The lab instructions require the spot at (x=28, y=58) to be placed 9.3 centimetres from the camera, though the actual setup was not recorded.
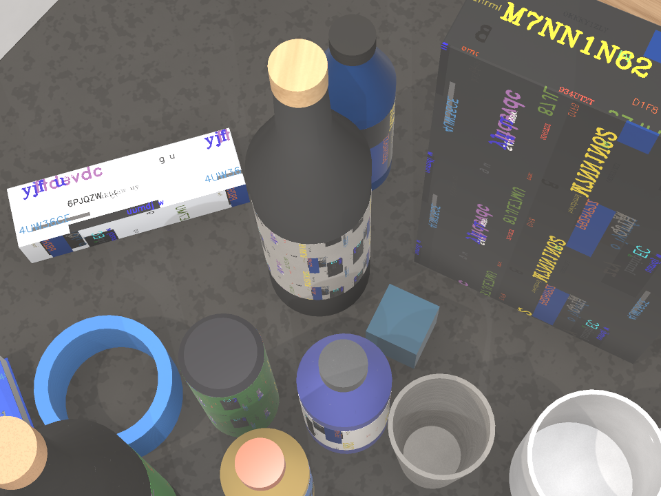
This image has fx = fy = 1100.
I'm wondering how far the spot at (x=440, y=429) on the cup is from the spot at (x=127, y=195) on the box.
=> 28.6 centimetres
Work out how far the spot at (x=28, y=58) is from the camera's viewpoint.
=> 90 centimetres
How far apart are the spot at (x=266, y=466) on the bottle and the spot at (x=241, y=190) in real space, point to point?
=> 24.2 centimetres
